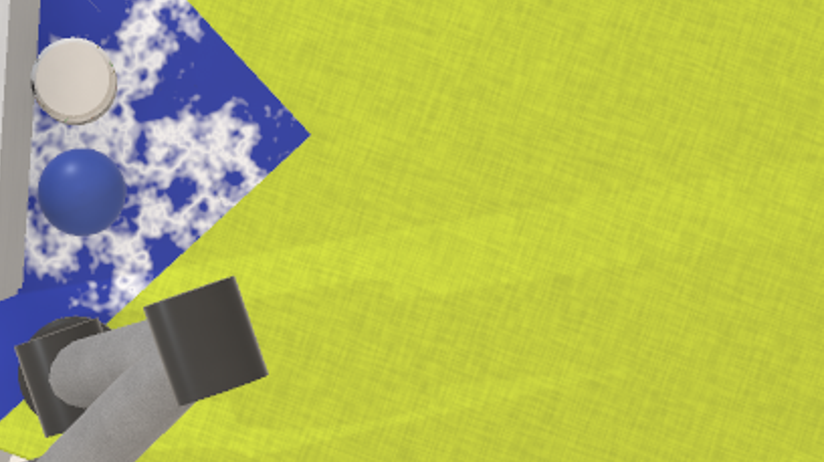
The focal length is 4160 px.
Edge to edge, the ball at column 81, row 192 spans 6cm.
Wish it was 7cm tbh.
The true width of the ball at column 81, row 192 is 6cm.
